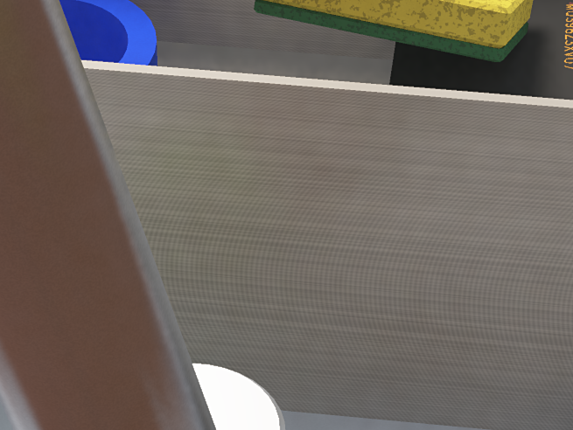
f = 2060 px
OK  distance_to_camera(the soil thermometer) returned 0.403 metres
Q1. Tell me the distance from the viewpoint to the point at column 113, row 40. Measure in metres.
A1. about 1.018 metres

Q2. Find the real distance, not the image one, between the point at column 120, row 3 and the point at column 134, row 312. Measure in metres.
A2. about 0.553 metres

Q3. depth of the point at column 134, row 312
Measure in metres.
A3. about 0.478 metres

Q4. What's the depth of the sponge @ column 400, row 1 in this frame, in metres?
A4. about 0.896 metres

